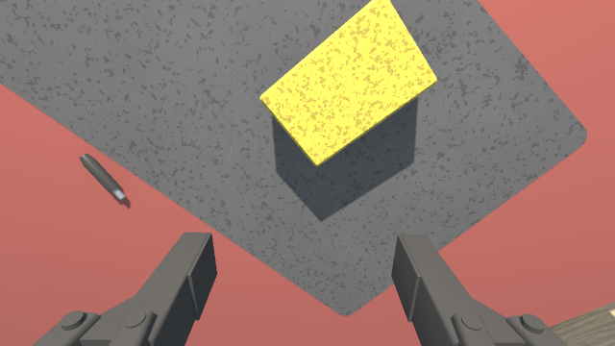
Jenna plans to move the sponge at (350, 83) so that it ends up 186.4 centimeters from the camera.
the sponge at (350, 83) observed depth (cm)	18.5
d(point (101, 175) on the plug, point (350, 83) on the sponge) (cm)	22.5
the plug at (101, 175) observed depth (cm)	25.7
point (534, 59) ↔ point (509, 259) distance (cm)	18
